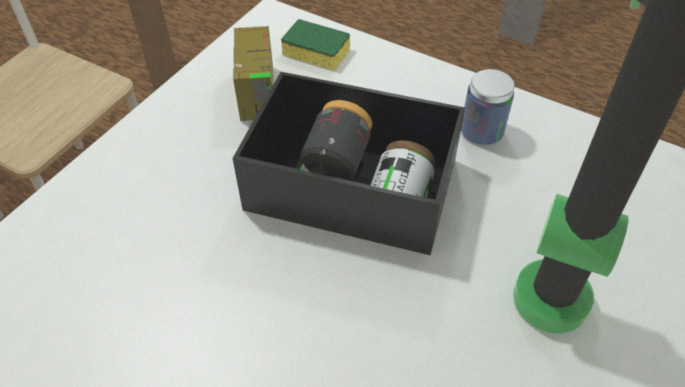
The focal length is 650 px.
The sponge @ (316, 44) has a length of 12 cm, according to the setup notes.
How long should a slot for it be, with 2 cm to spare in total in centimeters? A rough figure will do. Going by the figure you gave, it's 14 cm.
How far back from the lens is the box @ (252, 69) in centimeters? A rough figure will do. The depth at the box @ (252, 69) is 107 cm.
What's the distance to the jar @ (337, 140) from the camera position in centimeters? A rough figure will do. Measured from the camera, the jar @ (337, 140) is 89 cm away.
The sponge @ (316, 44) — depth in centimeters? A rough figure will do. The camera is separated from the sponge @ (316, 44) by 120 cm.
